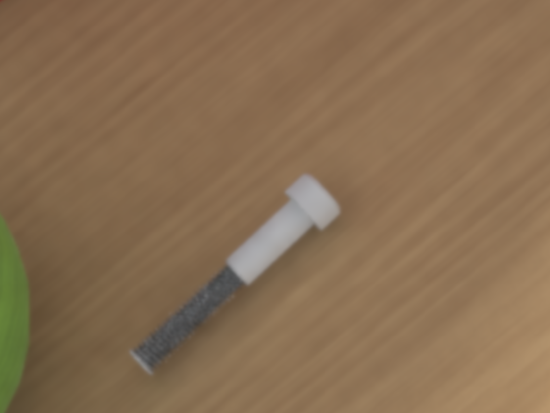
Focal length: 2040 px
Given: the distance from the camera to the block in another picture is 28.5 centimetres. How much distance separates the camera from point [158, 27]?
The depth is 39.9 centimetres.
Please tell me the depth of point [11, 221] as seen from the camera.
39 centimetres.
